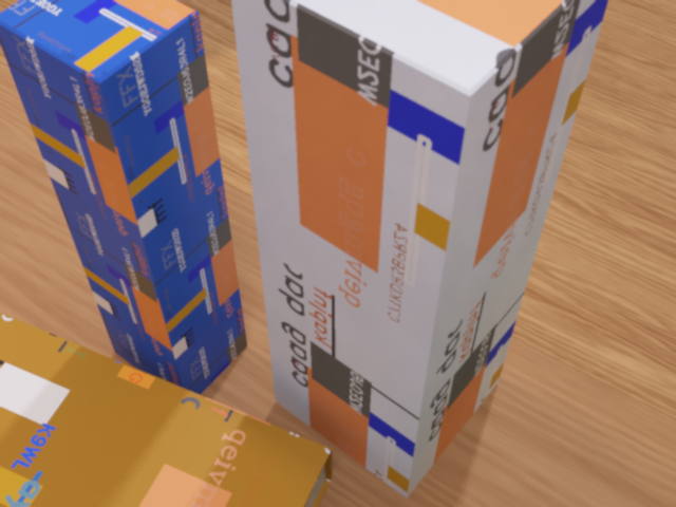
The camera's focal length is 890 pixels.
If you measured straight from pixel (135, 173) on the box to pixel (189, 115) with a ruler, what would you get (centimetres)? 2.5 cm
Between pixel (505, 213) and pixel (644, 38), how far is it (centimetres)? 171.8 cm
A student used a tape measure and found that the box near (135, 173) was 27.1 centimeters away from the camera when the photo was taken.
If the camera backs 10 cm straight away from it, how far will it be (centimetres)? 37.1 cm
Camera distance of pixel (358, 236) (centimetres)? 25.3 cm
